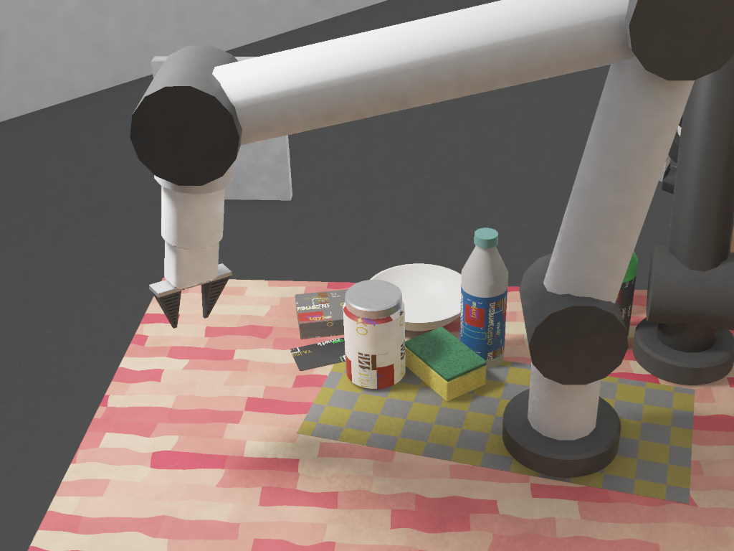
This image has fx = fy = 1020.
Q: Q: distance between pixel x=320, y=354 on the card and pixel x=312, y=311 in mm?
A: 75 millimetres
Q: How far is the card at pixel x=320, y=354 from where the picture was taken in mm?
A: 1405 millimetres
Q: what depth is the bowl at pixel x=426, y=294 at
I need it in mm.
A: 1517 millimetres
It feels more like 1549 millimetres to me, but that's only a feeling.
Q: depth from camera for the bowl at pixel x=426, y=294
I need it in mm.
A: 1517 millimetres
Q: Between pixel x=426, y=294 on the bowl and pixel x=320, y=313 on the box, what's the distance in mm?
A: 172 millimetres
